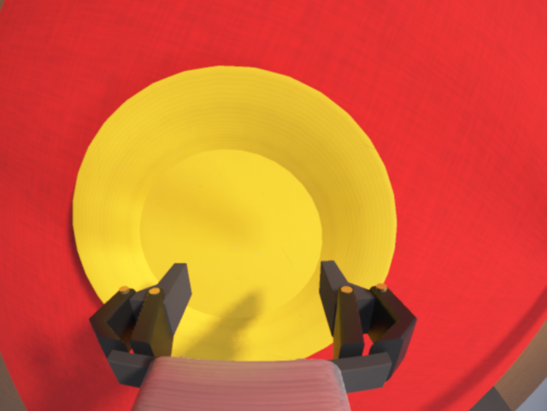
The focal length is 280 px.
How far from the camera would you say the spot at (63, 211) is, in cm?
15.3 centimetres
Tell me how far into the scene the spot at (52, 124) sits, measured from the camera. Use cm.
13.5 centimetres
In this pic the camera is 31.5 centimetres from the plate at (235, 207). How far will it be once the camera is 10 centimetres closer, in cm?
21.5 centimetres
